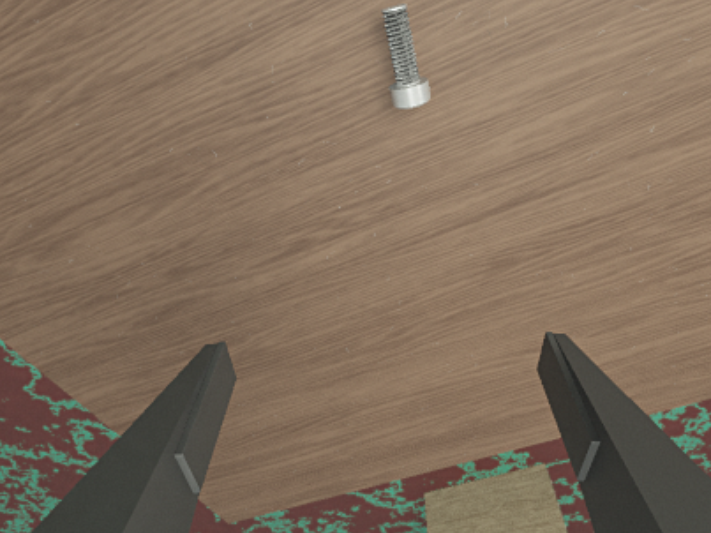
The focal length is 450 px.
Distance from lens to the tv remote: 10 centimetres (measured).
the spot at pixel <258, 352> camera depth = 44 centimetres.
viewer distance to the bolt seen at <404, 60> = 26 centimetres.
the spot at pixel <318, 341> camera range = 43 centimetres.
